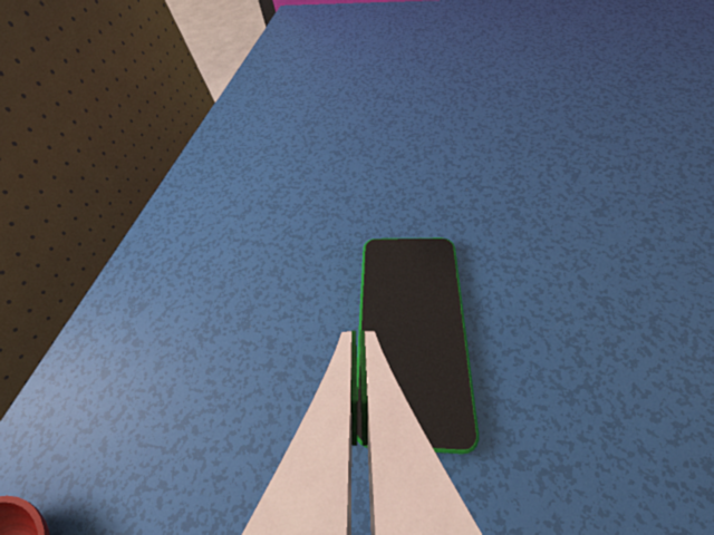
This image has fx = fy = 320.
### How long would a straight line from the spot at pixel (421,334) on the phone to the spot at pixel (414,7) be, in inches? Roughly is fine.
I get 21 inches.

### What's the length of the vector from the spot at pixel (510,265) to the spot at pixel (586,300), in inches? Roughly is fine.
Straight line: 2 inches.

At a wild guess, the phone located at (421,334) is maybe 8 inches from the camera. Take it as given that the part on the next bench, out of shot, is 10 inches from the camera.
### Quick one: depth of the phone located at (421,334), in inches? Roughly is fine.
About 9 inches.

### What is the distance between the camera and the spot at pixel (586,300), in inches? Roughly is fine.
Close to 9 inches.

